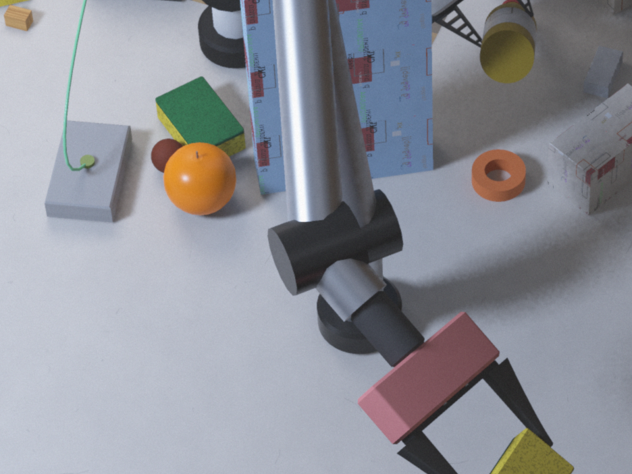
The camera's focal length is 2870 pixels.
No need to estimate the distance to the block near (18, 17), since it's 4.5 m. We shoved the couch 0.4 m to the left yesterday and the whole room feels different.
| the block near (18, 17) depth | 4.5 m |
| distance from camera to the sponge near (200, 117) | 4.3 m |
